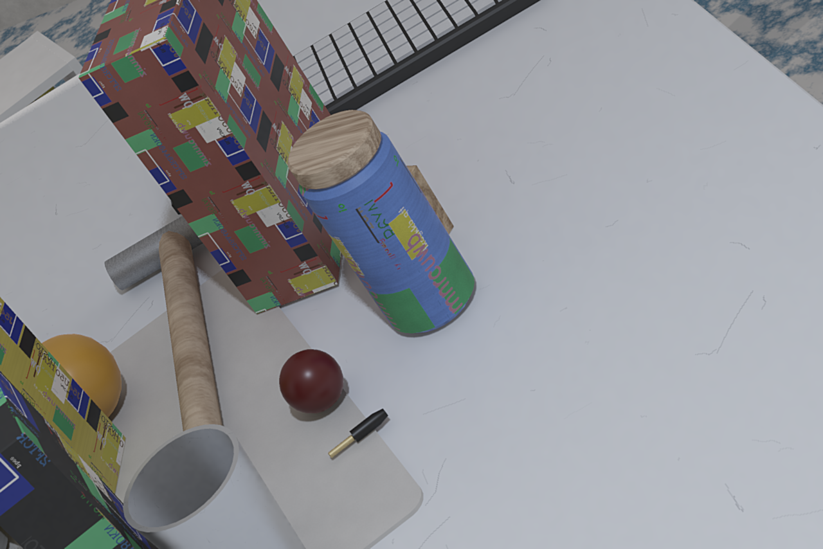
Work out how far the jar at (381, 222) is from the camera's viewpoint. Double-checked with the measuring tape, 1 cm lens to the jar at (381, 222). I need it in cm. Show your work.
1 cm can't be right, so I'll go by the picture.
True size ≈ 6.0 cm
Edges: (340, 251), (423, 194)
Apparent size = √((423 − 340)² + (251 − 194)²) = 101 px
Focal length ≈ 1430 px
Depth = focal length × true size ÷ apparent size = 1430 × 6.0 ÷ 101 = 85.0 cm
